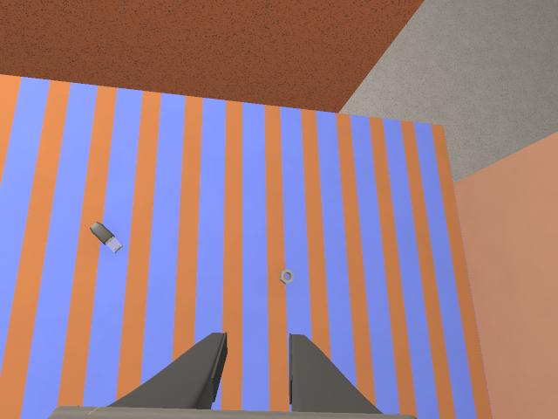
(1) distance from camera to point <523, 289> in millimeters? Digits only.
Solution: 713
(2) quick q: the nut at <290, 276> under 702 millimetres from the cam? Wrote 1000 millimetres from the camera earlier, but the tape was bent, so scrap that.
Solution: yes
